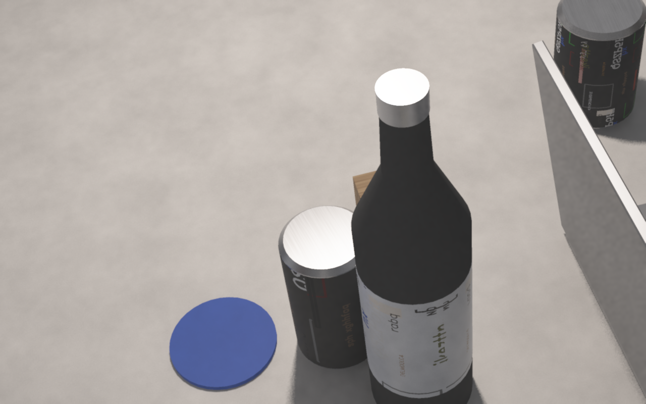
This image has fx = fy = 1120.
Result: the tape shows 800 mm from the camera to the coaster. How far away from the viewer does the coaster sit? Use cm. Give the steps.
Depth = 80.0 cm (your figure)
No estimate is needed, so the answer is 80.0 cm.
